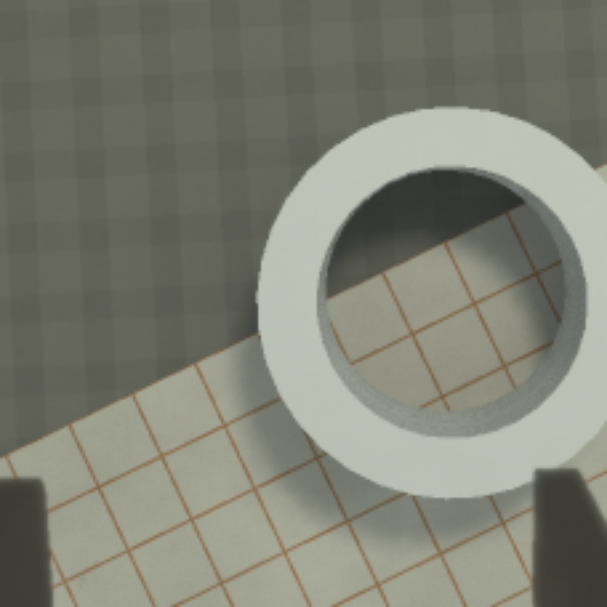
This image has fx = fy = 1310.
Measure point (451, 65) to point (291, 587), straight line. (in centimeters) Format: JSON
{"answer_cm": 17.2}
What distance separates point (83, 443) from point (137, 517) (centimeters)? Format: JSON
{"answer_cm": 2.9}
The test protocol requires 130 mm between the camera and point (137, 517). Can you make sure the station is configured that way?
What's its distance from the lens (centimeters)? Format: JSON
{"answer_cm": 42.6}
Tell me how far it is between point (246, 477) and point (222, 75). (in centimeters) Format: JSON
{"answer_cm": 12.7}
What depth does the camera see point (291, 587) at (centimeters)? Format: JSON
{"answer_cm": 42.4}
